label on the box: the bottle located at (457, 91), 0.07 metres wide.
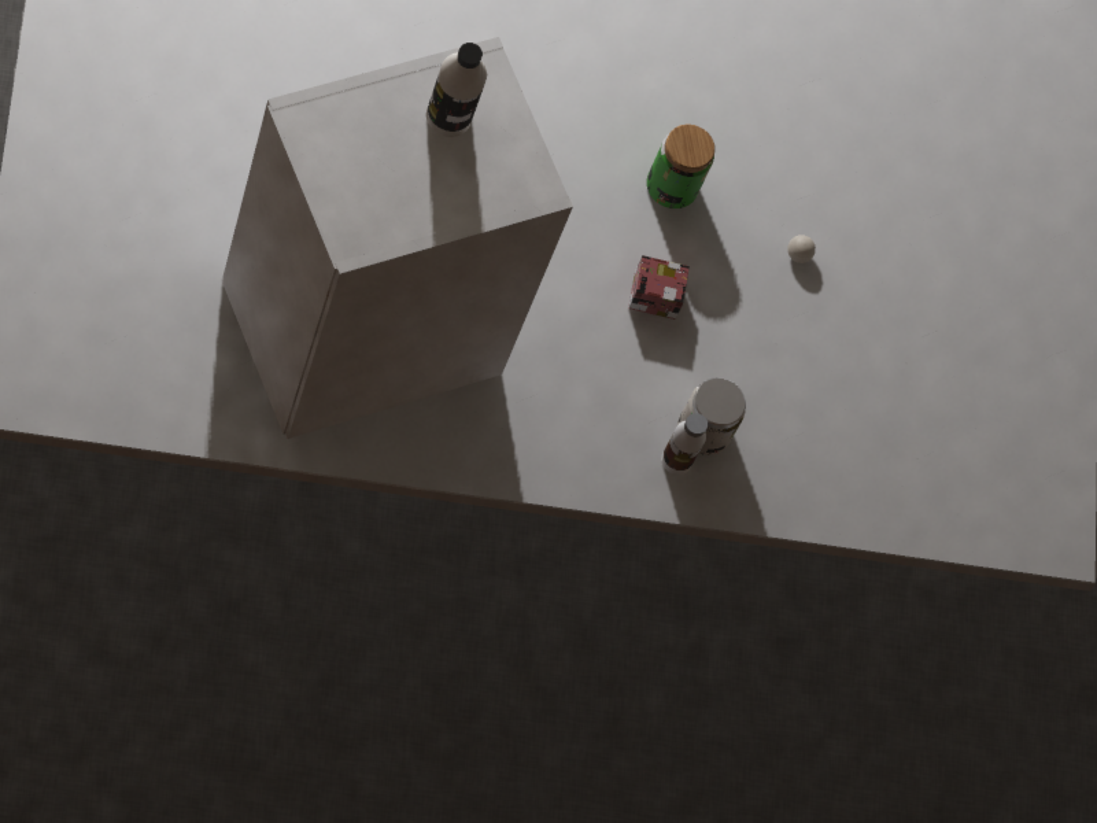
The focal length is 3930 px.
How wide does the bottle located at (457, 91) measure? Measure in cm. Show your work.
True size ~ 7.0 cm, as given
There's nothing to calculate: the width is 7.0 cm.
